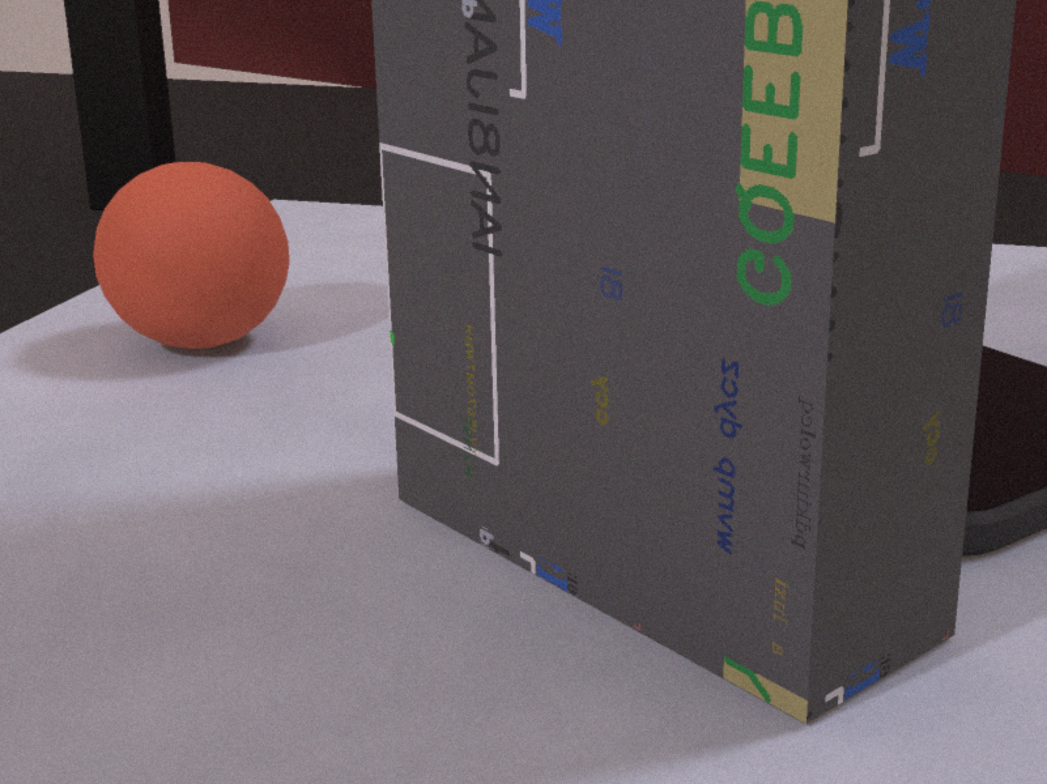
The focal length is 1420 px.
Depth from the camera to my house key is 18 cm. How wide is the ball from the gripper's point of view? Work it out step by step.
Depth ~ 31.7 cm
Opposite edges: (94, 255), (288, 255)
Span in pixels = 288 - 94 = 194 px
Actual span = depth * span in pixels / focal length = 31.7 * 194 / 1420 = 4.3 cm
